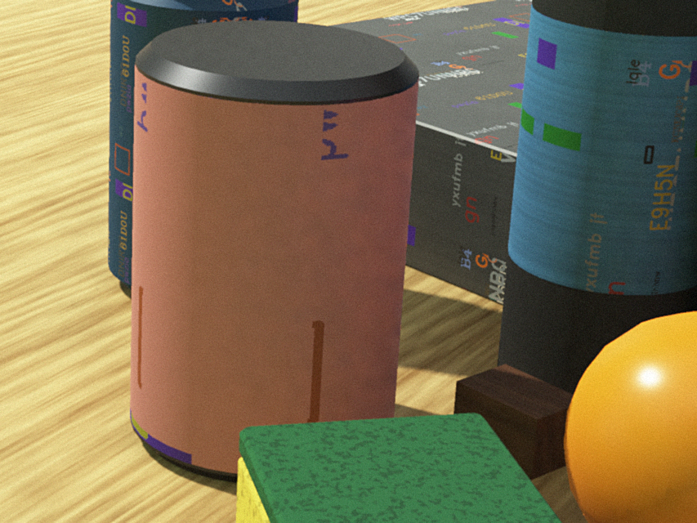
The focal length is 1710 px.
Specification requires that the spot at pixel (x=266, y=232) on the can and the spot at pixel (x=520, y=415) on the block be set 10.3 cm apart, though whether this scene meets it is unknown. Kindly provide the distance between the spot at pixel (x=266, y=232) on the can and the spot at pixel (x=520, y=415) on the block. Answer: 9.1 cm
